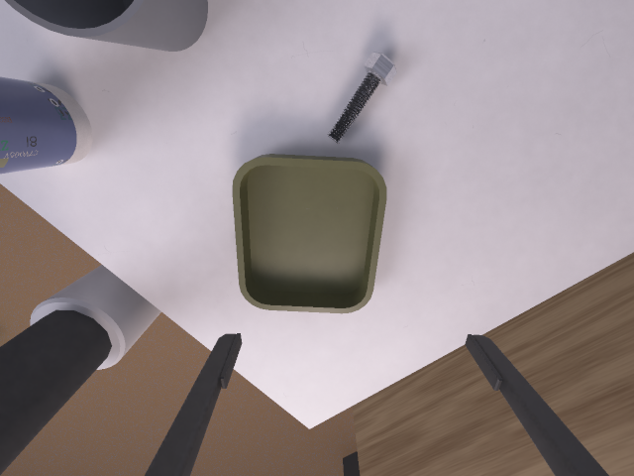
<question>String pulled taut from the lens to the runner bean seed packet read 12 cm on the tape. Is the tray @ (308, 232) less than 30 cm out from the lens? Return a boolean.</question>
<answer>True</answer>
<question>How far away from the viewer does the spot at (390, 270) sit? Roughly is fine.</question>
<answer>26 cm</answer>
